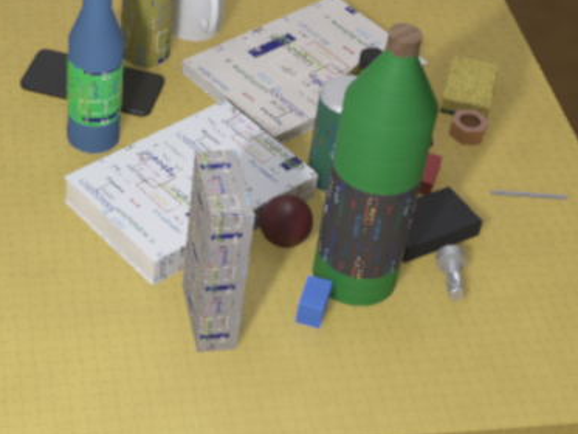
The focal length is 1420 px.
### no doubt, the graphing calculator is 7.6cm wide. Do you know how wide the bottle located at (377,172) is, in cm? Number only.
8

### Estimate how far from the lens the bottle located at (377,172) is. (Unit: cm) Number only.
132

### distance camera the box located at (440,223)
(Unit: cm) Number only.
151

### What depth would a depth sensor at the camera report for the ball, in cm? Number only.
146

